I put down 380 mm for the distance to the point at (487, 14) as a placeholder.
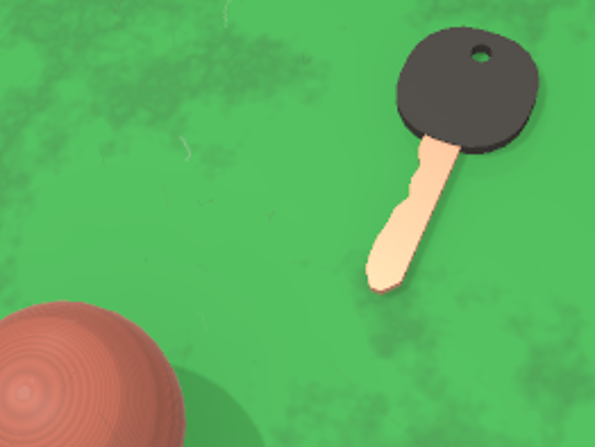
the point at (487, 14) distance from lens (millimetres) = 221
